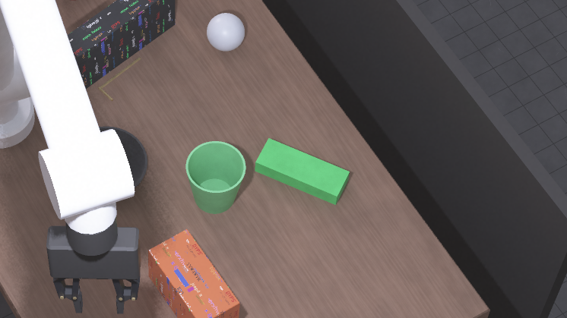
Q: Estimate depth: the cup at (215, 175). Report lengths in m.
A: 2.51
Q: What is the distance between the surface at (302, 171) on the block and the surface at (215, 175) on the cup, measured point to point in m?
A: 0.12
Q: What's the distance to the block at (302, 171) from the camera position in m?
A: 2.5
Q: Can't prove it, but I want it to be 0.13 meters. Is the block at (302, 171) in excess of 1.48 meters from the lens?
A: yes
